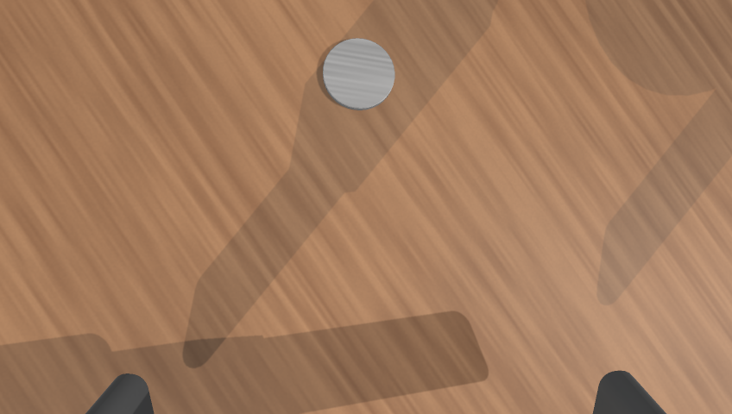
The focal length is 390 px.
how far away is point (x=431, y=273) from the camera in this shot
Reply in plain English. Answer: Roughly 11.2cm from the viewpoint.
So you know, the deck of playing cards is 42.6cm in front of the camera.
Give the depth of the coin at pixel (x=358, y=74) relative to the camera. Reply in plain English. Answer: It's roughly 11.2cm from the lens.
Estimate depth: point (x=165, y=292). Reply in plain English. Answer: Approximately 10.5cm.
